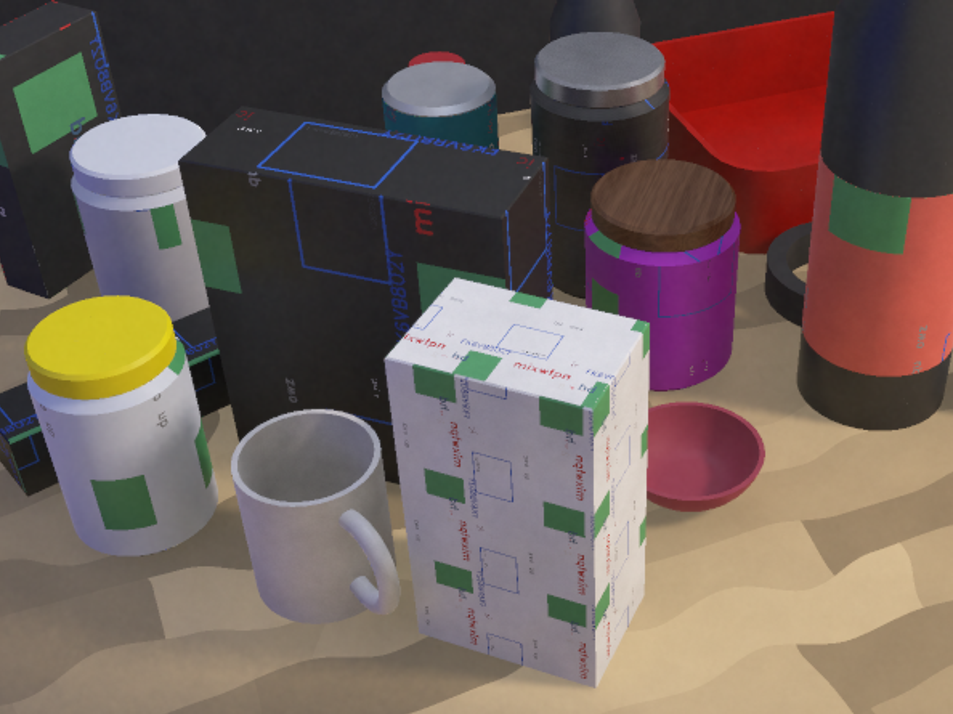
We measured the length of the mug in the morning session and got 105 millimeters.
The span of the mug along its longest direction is 105 millimeters.
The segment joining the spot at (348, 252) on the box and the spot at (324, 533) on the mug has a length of 136 millimeters.
